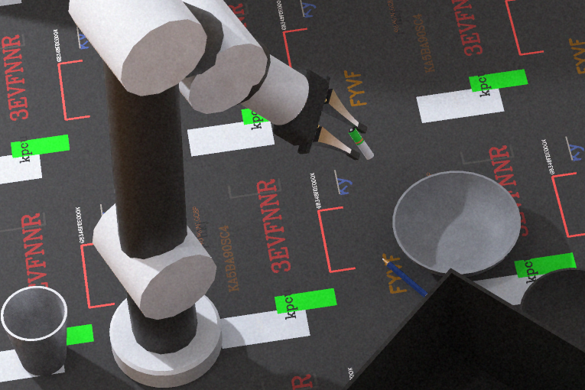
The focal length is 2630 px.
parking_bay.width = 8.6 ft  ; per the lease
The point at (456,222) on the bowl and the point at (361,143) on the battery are 0.7 ft apart.
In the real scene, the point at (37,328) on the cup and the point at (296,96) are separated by 1.5 ft, point to point.
